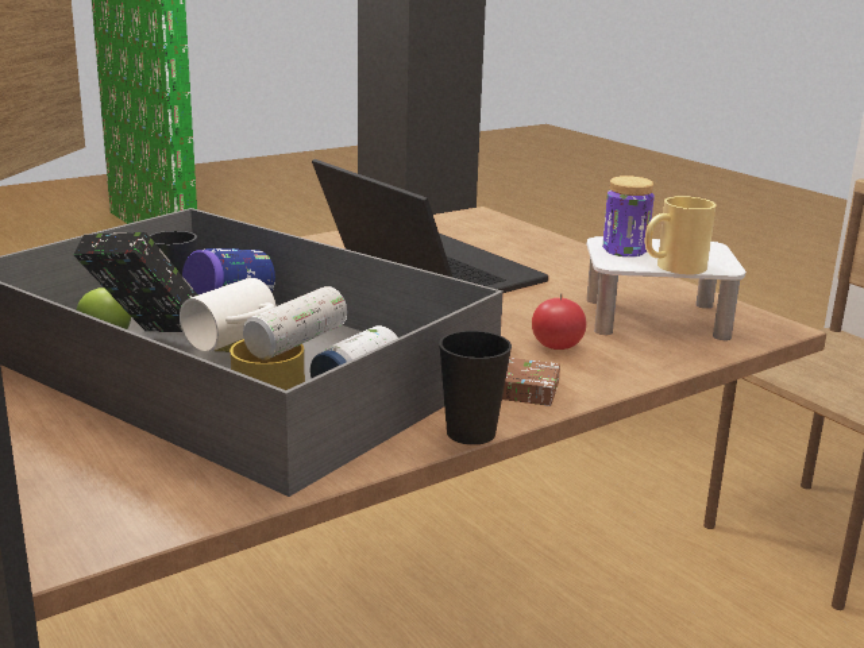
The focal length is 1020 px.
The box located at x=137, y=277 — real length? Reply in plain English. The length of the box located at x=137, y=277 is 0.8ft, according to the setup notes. It's 0.8ft, as stated.
